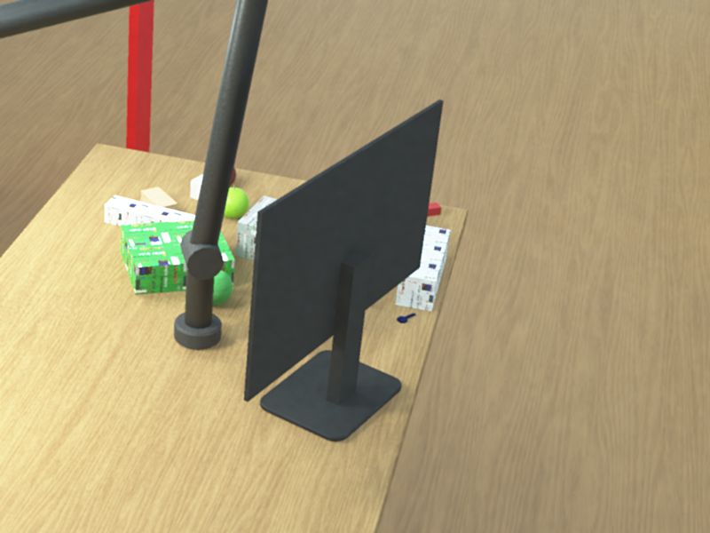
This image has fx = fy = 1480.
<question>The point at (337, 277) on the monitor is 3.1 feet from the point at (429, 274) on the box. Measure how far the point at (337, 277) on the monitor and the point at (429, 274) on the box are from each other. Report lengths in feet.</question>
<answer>3.1</answer>
